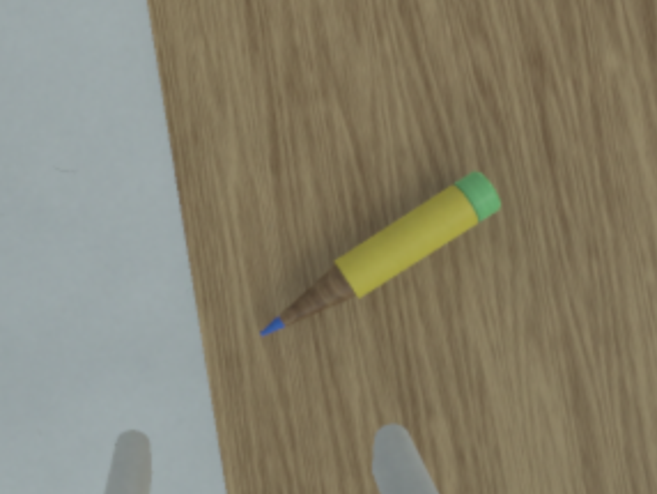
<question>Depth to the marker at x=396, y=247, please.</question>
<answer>Roughly 10.3 inches.</answer>
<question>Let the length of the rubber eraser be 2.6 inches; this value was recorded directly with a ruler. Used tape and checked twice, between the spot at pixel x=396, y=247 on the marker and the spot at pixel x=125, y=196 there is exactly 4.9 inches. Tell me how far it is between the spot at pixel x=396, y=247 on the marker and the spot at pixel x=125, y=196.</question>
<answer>4.9 inches.</answer>
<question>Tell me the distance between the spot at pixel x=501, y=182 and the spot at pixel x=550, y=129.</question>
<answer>Roughly 1.1 inches.</answer>
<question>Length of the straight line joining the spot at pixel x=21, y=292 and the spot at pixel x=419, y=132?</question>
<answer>Roughly 7.6 inches.</answer>
